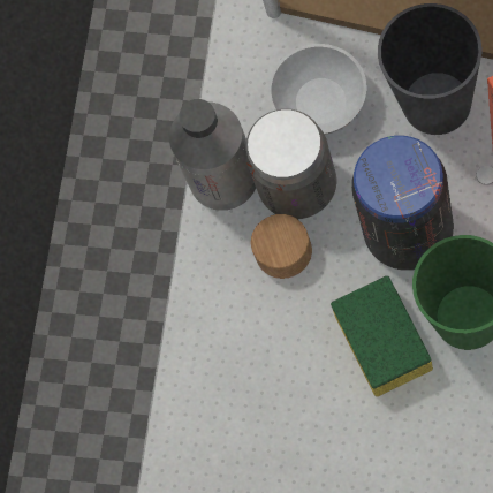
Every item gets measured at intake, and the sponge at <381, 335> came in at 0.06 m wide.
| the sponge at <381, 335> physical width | 0.06 m |
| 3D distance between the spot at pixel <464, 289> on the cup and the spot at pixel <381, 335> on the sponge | 0.1 m |
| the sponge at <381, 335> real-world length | 0.1 m |
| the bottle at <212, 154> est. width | 0.06 m |
